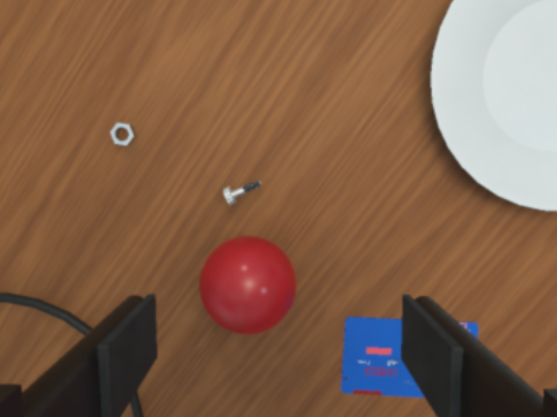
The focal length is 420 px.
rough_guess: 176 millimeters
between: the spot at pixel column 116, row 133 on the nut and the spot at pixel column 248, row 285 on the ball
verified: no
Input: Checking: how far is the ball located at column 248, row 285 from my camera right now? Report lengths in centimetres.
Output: 22 centimeters
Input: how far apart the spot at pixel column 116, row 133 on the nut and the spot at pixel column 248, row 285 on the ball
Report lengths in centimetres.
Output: 12.7 centimeters
